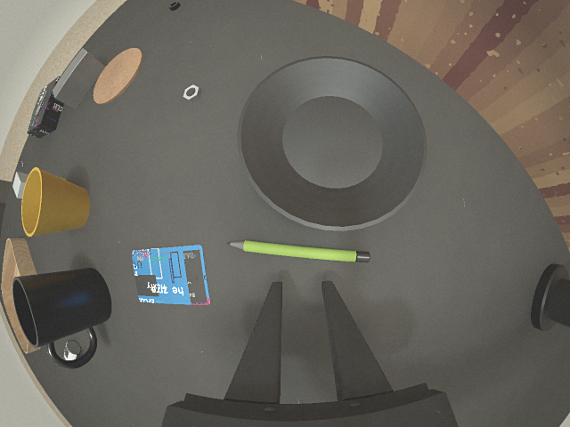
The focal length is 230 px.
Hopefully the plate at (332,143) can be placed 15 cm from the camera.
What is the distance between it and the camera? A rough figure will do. 18 cm
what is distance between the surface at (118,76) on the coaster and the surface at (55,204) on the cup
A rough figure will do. 19 cm
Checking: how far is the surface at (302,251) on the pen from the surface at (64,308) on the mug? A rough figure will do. 23 cm
